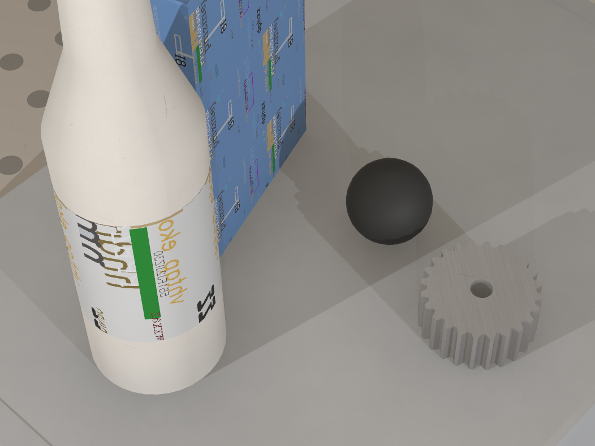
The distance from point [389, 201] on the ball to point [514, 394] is 10 cm.
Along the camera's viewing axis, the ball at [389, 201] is 61.4 cm out.
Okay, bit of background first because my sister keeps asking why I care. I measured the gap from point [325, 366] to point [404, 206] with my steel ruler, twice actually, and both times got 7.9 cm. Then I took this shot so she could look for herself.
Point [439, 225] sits 65 cm from the camera.
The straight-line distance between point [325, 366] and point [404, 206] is 7.9 cm.
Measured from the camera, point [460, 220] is 65.2 cm away.
